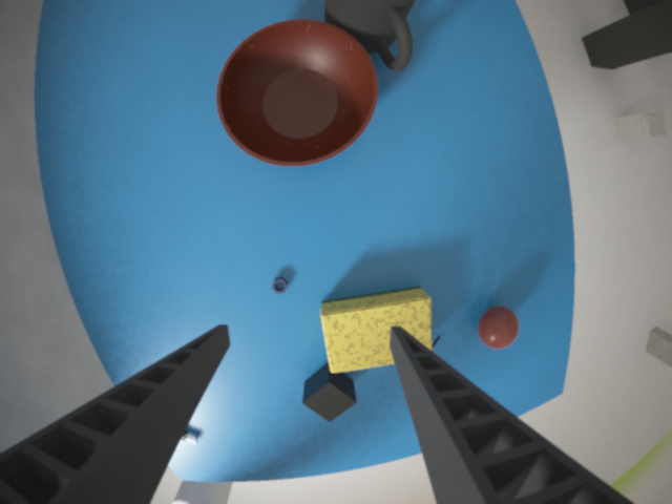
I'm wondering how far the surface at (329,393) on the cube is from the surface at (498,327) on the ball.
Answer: The 3D distance between the surface at (498,327) on the ball and the surface at (329,393) on the cube comes to 6.5 in.
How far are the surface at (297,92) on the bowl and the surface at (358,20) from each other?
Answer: A string stretched from the surface at (297,92) on the bowl to the surface at (358,20) would measure 3.2 in.
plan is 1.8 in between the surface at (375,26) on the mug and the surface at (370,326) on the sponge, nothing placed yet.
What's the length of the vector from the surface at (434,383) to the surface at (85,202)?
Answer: A straight line from the surface at (434,383) to the surface at (85,202) would be 13.8 in long.
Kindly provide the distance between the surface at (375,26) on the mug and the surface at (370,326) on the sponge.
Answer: Between the surface at (375,26) on the mug and the surface at (370,326) on the sponge, the distance is 9.3 in.
